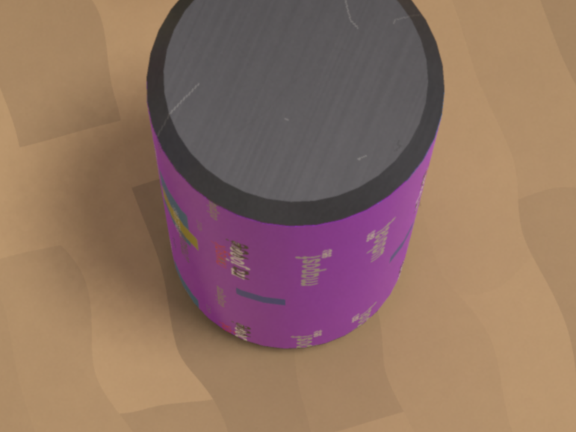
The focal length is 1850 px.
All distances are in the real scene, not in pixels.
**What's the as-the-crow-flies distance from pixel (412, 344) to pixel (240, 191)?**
0.13 m

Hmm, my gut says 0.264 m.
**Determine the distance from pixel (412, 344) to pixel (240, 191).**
0.13 m

